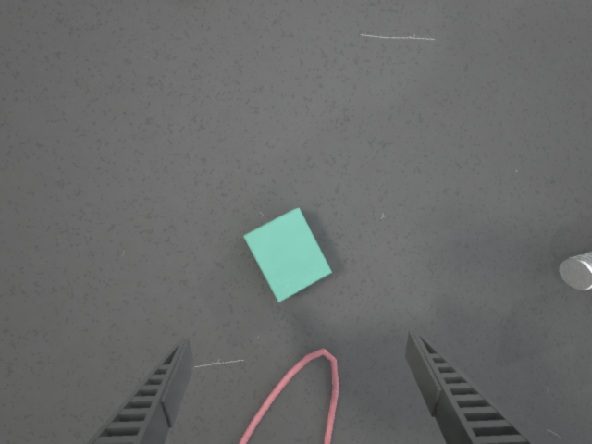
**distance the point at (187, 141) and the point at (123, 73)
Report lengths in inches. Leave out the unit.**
1.9

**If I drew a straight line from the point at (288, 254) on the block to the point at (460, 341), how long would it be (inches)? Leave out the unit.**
5.1

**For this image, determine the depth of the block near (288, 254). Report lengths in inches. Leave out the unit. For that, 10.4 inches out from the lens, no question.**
10.4

